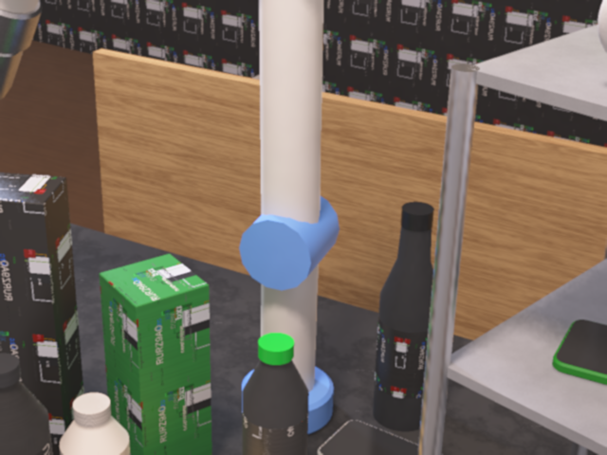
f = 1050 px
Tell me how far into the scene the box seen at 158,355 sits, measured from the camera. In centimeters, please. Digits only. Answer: 89.9
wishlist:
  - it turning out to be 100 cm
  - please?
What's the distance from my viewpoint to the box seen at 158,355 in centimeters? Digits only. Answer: 89.9
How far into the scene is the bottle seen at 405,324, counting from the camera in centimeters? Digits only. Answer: 98.8
